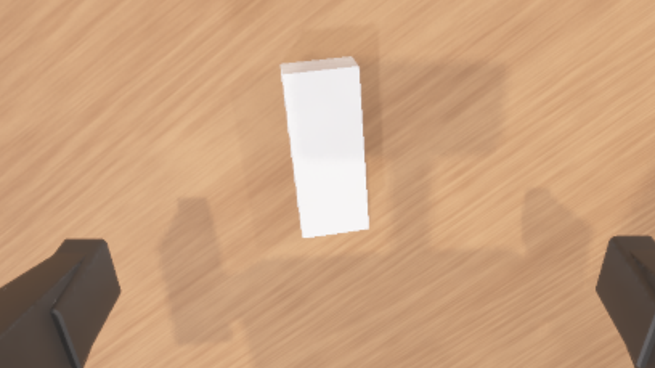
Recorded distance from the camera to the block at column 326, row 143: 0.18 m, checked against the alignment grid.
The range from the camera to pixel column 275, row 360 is 0.232 m.
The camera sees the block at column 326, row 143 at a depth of 0.18 m.
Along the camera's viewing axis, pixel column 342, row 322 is 0.228 m out.
